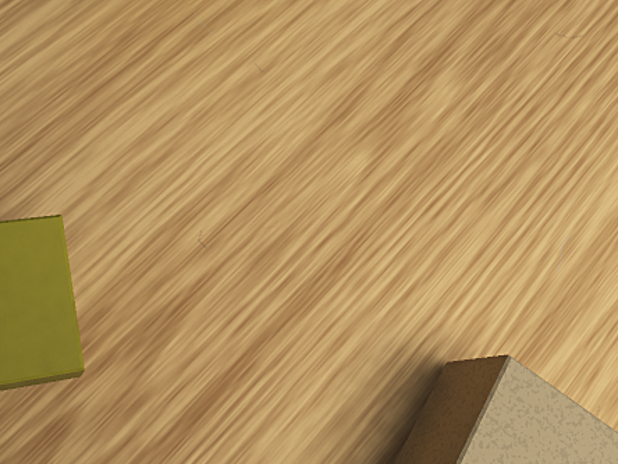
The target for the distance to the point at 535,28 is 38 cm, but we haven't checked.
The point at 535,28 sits 28 cm from the camera.
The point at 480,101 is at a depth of 26 cm.
